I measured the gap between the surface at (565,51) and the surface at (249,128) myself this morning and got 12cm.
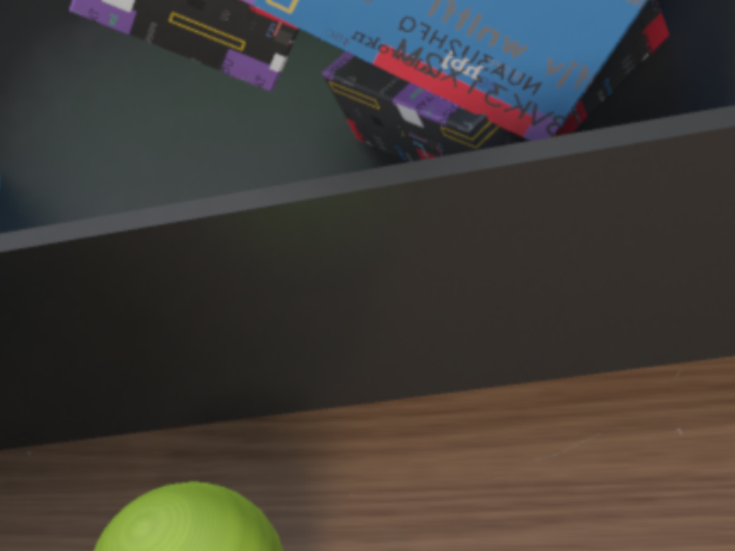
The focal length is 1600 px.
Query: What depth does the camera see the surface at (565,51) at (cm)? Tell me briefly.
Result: Depth: 34.3 centimetres.
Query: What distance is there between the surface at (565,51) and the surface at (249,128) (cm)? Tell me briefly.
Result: I get 12 centimetres.
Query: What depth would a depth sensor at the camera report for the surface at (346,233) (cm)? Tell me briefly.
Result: Depth: 31.2 centimetres.
